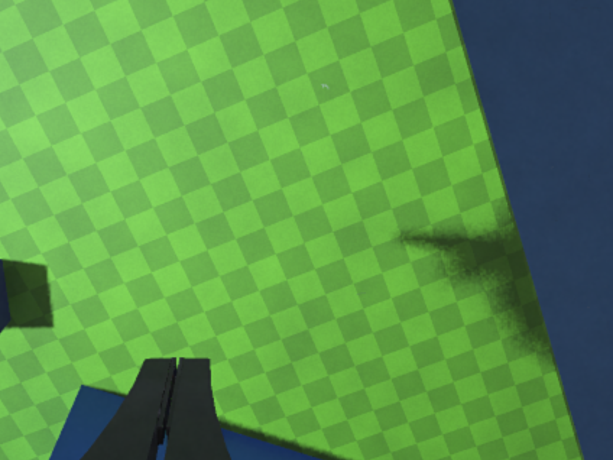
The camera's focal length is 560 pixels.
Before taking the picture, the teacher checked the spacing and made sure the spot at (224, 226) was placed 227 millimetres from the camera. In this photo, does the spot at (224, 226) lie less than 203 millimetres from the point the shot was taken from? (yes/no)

no

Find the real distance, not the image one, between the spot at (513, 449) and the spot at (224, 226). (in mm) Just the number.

175

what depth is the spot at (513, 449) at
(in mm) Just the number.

282

